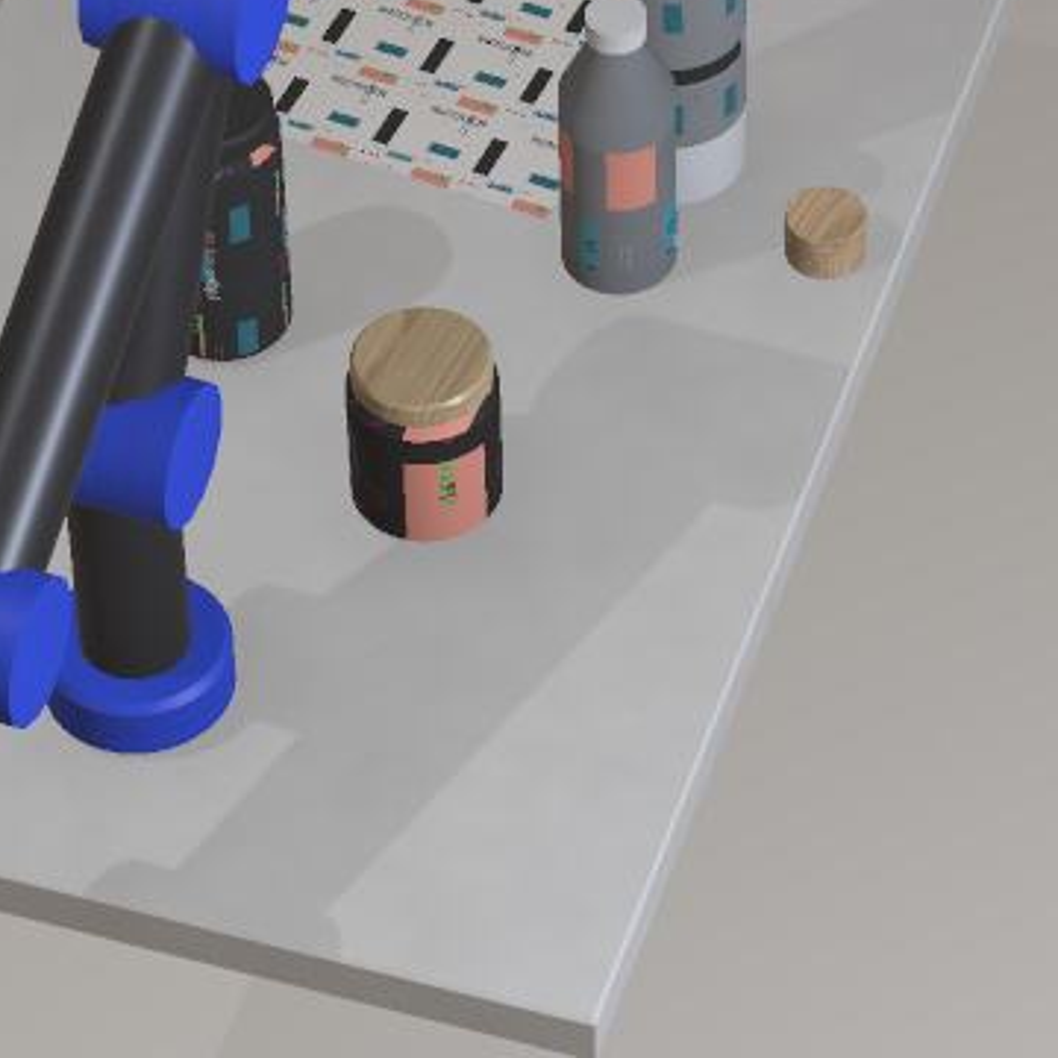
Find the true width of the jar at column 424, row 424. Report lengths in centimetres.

7 cm

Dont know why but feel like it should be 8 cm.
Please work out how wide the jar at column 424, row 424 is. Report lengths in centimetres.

7 cm

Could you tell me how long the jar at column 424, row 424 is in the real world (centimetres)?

11 cm

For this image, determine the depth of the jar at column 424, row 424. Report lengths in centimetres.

317 cm

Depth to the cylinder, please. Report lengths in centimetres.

333 cm

